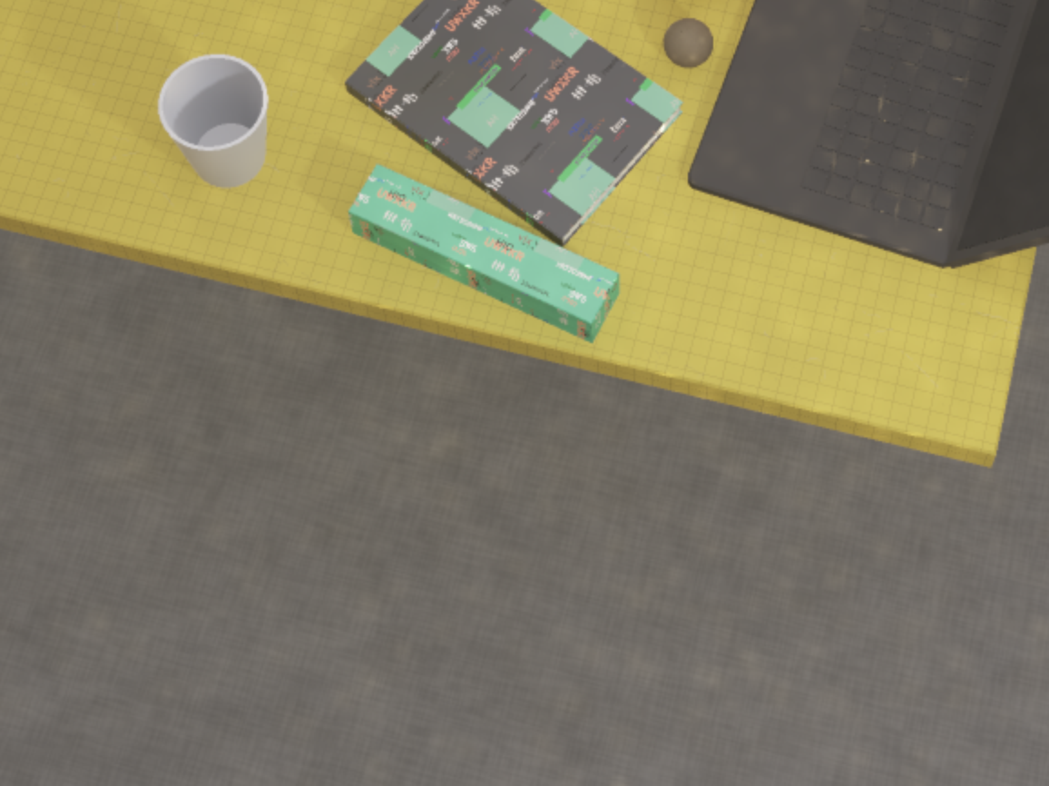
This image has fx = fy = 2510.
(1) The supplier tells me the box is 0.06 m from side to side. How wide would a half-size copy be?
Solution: 0.03 m.
